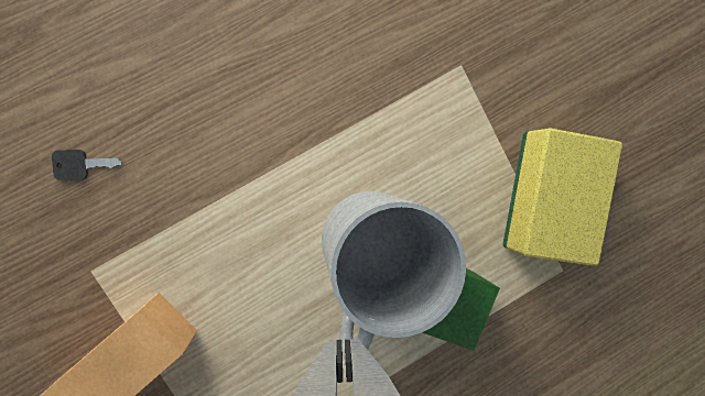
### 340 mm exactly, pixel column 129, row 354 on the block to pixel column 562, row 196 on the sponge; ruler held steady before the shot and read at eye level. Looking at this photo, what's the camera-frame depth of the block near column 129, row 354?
~286 mm

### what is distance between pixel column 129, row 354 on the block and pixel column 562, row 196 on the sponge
340 mm

